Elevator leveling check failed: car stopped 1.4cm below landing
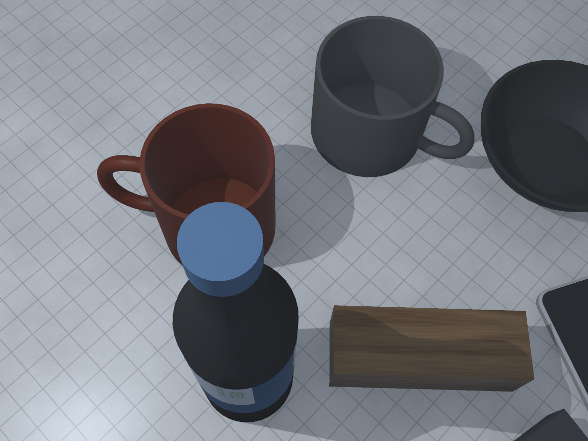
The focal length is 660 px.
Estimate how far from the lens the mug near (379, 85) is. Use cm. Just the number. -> 53.5
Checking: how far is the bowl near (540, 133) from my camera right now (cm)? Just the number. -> 52
